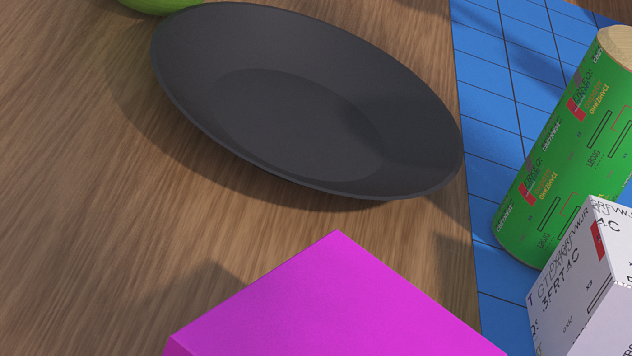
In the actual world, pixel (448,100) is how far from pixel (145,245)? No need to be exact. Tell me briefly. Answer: Straight-line distance, pixel (448,100) to pixel (145,245): 30 cm.
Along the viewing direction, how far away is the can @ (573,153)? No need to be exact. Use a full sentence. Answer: The can @ (573,153) is at a depth of 63 cm.
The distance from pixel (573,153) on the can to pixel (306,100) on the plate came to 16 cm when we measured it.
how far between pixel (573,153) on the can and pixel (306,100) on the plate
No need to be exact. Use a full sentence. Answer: A straight line from pixel (573,153) on the can to pixel (306,100) on the plate would be 16 cm long.
